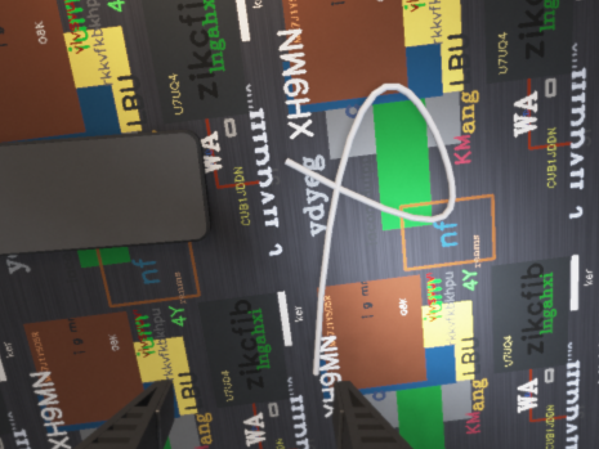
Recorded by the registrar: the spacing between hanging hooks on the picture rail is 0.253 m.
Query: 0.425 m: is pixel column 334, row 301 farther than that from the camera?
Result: no
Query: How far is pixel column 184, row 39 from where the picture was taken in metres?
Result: approximately 0.233 m
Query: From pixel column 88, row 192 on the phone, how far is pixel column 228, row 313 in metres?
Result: approximately 0.115 m
